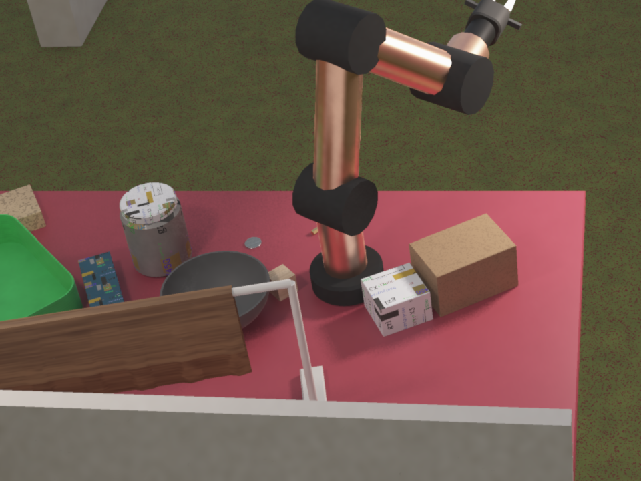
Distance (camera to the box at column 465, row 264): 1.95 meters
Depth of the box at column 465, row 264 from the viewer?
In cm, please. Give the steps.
Distance = 195.0 cm (your figure)
There's nothing to calculate: the depth is 195.0 cm.
